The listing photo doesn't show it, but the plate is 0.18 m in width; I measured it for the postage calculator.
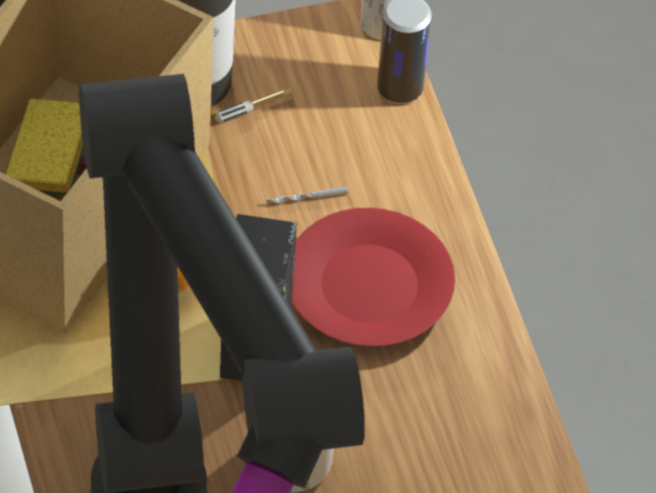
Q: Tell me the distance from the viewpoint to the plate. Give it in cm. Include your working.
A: Actual size ≈ 18.0 cm (your figure)
Edges: (294, 272), (454, 281)
Apparent size = sqrt((454 - 294)^2 + (281 - 272)^2) = 160 px
Focal length ≈ 3720 px
Depth = focal length * actual size / apparent size = 3720 * 18.0 / 160 = 418.5 cm
